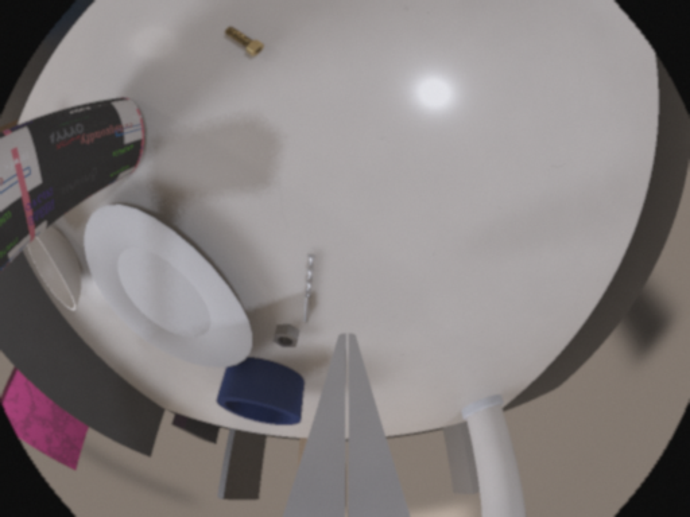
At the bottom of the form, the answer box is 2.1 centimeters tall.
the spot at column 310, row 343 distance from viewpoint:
19 centimeters
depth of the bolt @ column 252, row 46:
6 centimeters
